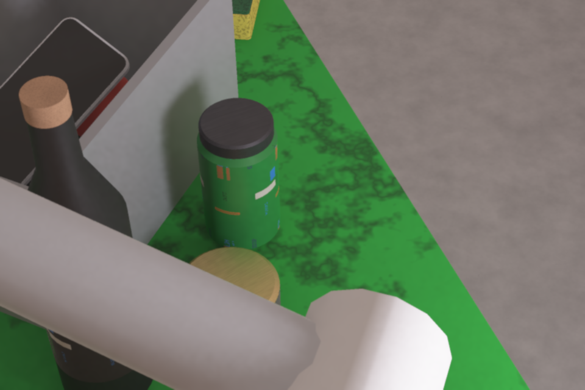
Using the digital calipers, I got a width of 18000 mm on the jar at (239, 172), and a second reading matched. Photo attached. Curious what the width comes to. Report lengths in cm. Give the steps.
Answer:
18000 mm can't be right, so I'll go by the picture.
Distance ≈ 94.8 cm
Edges: (199, 174), (277, 172)
Span in pixels = √((277 - 199)² + (174 - 172)²) = 78 px
Focal length ≈ 1130 px
Physical span = distance · span in pixels / focal length = 94.8 · 78 / 1130 = 6.5 cm
